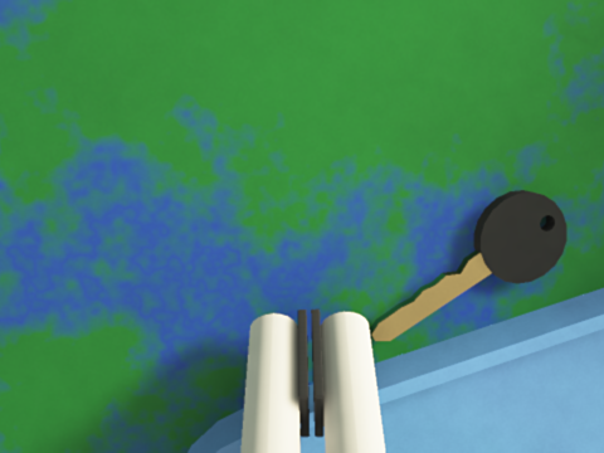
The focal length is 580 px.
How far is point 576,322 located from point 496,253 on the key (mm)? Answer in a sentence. Point 496,253 on the key and point 576,322 are 25 millimeters apart.
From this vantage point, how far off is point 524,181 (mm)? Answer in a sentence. The depth of point 524,181 is 142 millimeters.
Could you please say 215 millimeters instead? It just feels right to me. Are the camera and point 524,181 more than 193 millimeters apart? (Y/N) N.
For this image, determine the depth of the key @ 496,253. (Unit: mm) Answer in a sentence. The z-distance from the camera to the key @ 496,253 is 141 millimeters.
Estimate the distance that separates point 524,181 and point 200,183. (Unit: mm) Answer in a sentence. Taking depth into account, point 524,181 and point 200,183 are 78 millimeters apart.
